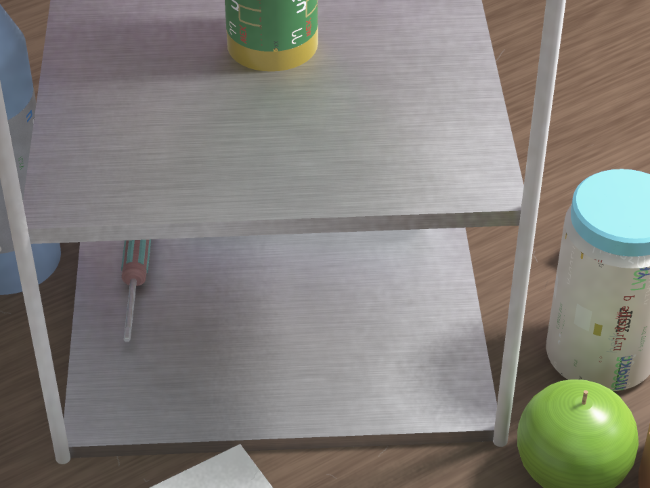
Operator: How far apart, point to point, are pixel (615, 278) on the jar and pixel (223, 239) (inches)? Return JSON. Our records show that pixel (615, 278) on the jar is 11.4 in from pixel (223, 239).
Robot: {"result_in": 11.4}
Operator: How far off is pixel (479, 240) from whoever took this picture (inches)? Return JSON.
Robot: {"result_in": 41.5}
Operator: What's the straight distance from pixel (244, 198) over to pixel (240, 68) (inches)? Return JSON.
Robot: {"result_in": 4.5}
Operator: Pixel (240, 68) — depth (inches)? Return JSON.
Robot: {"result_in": 34.8}
